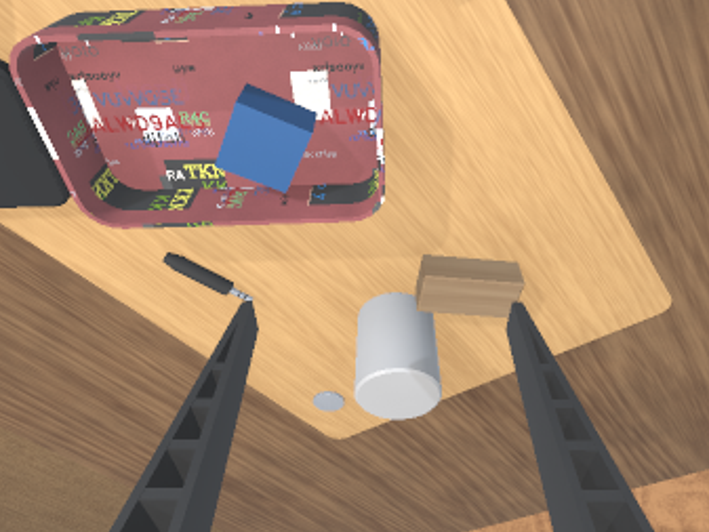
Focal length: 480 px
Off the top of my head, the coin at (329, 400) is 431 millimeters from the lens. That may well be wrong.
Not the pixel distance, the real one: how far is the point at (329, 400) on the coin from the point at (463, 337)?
About 108 millimeters.
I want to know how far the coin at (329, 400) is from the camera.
About 351 millimeters.
